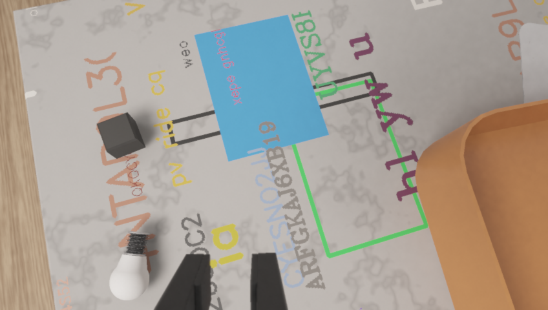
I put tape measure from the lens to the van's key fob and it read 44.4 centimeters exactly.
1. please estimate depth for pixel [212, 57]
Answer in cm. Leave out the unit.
27.4
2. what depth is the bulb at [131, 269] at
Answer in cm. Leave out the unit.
21.5
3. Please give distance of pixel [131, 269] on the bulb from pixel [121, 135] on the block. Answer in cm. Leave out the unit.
8.3
